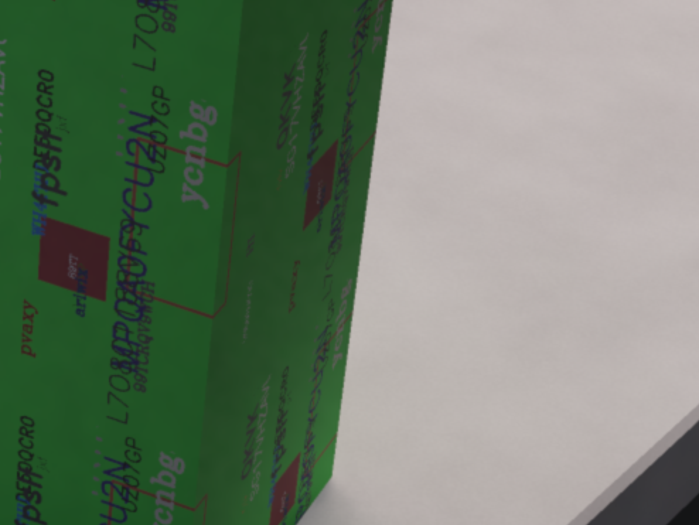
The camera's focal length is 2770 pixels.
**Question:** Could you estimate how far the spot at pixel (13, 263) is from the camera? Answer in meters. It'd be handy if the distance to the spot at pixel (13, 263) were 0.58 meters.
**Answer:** 0.49

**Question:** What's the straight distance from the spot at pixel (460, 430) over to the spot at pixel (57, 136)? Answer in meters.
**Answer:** 0.16

